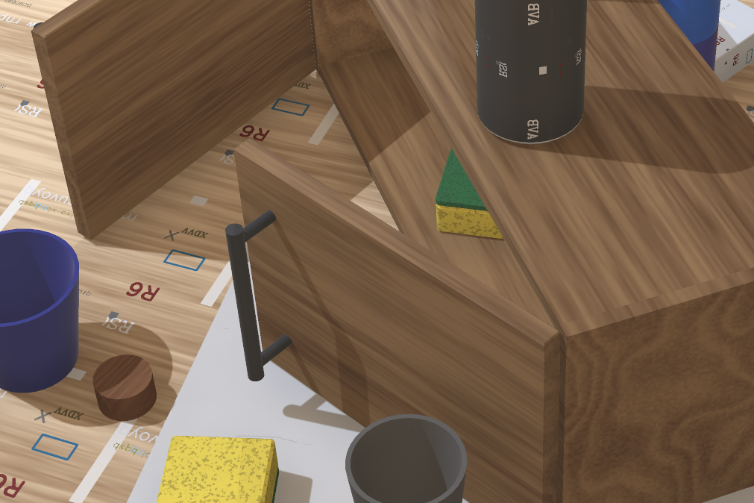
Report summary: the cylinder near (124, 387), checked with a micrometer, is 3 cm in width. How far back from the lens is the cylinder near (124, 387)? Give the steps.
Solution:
True size ~ 3.0 cm (your figure)
Endpoints: (95, 395), (153, 380)
Apparent size = sqrt((153 - 95)**2 + (395 - 380)**2) = 60 px
Focal length ~ 1760 px
Distance from the camera = focal length * true size / apparent size = 1760 * 3.0 / 60 = 88.0 cm
